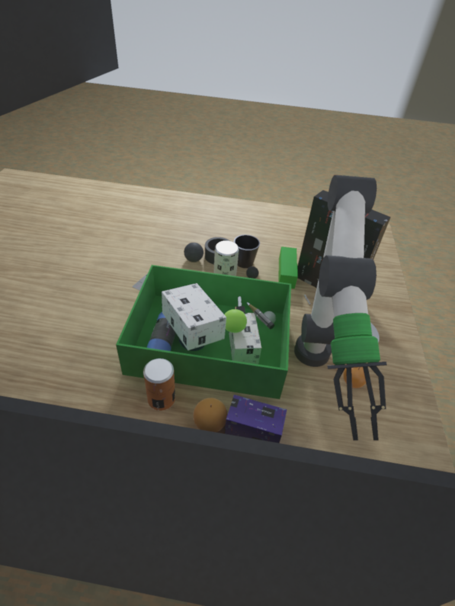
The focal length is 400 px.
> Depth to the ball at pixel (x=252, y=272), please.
about 126.5 centimeters
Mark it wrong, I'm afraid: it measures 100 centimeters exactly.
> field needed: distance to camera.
100 centimeters
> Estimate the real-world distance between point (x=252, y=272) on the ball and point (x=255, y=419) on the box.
about 42.9 centimeters
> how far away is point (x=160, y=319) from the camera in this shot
about 84.1 centimeters
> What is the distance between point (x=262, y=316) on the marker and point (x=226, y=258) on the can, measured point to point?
about 20.4 centimeters
